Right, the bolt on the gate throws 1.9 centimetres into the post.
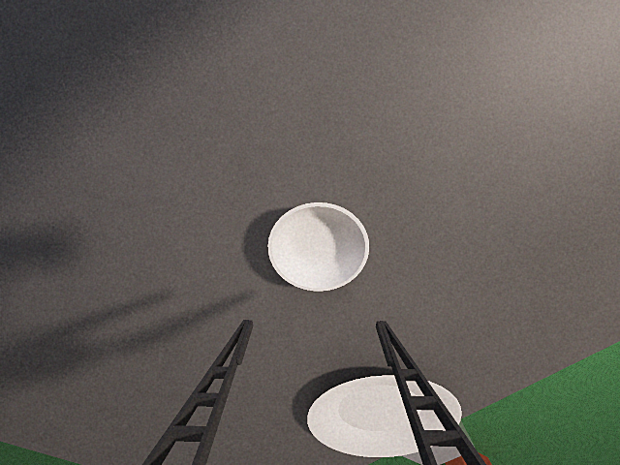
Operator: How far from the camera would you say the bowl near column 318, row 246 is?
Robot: 19 centimetres
